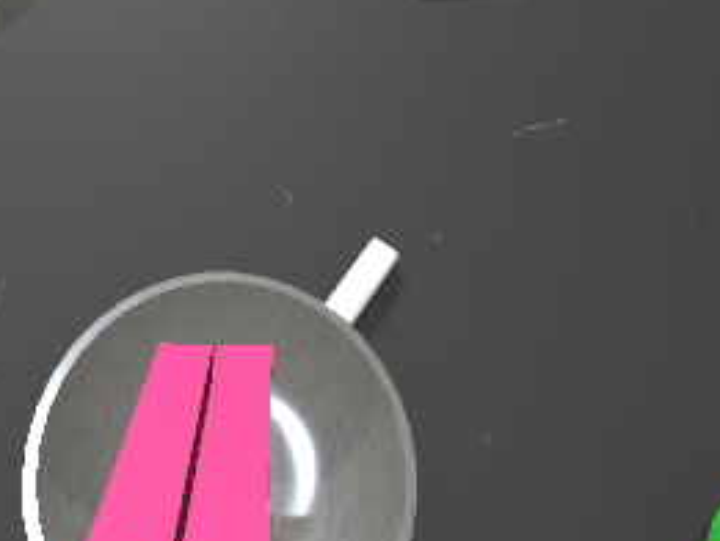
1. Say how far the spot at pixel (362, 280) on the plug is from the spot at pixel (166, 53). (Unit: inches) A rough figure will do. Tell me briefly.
They're about 5 in apart.
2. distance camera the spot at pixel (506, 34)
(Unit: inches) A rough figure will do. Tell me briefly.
Around 13 in.
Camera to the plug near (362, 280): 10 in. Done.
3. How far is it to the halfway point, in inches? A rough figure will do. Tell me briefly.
That would be 5 in.
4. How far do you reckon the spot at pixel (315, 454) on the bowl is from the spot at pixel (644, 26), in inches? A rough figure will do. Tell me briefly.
11 in
